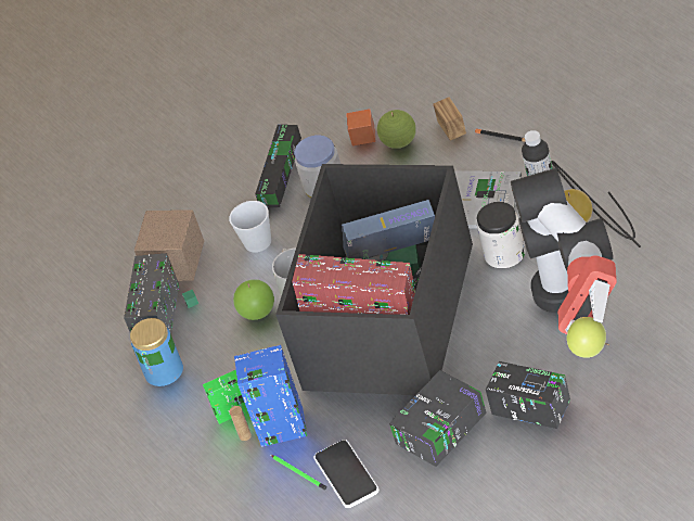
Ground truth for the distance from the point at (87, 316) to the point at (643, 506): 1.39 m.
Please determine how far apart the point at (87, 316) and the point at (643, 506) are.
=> You said it's 1.39 m.
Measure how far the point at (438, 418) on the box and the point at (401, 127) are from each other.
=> It comes to 0.87 m.
